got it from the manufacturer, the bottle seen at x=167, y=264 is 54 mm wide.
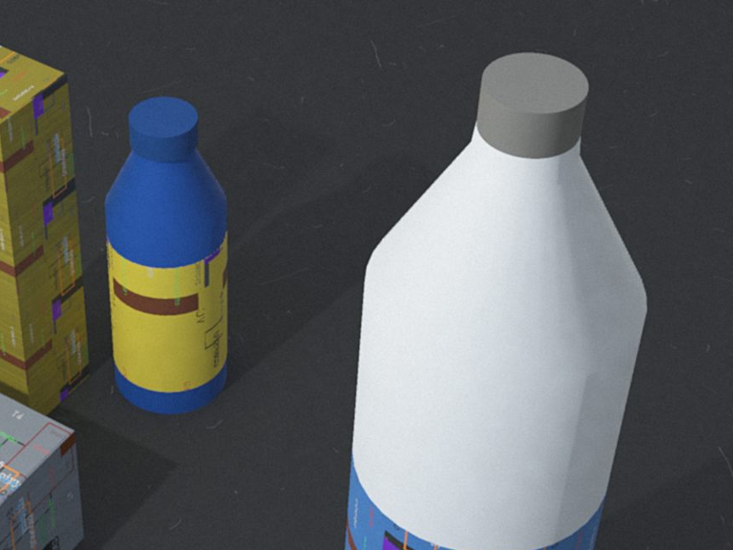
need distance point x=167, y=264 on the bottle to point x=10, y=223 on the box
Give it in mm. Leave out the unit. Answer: 75
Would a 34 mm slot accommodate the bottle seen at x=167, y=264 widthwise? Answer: no
